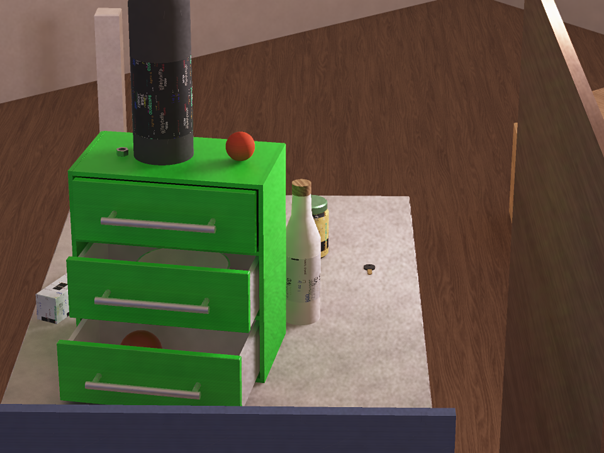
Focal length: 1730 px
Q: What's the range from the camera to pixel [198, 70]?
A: 637 centimeters.
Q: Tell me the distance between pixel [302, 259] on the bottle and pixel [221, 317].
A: 26 centimeters.
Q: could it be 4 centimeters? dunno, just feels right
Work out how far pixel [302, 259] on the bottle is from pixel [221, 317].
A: 26 centimeters.
